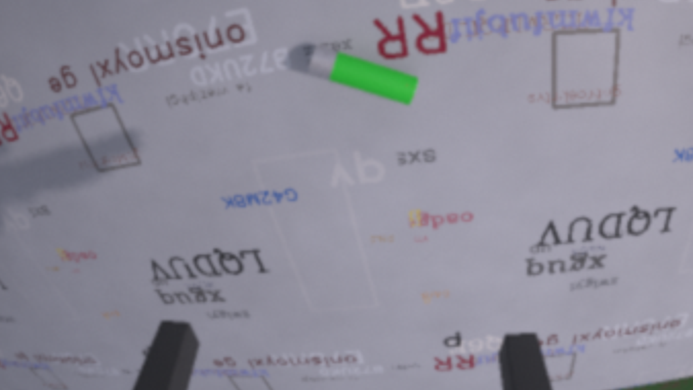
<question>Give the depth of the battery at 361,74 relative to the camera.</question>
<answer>That's 22.4 cm.</answer>
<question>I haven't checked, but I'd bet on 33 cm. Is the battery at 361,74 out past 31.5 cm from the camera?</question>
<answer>No.</answer>
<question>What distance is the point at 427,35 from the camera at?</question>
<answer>It's roughly 22.3 cm from the lens.</answer>
